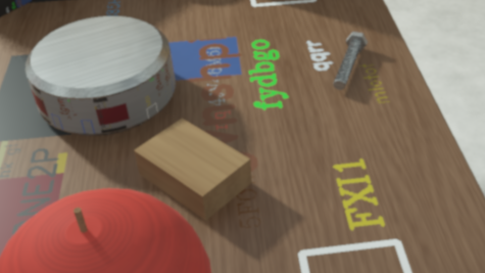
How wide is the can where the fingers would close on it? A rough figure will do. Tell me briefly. Maybe 8cm.
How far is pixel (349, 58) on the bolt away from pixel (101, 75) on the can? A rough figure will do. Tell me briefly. 16cm or so.
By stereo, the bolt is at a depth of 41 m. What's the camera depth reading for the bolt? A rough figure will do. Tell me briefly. Roughly 41cm. The 41 m figure must have the wrong number or unit.
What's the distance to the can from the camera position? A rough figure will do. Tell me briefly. Around 36cm.
